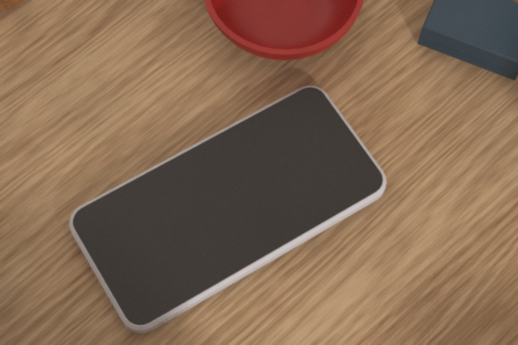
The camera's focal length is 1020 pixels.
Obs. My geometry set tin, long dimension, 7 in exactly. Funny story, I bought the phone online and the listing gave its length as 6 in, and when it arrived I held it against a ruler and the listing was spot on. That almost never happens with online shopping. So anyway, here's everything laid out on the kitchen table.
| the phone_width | 3 in |
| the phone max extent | 6 in |
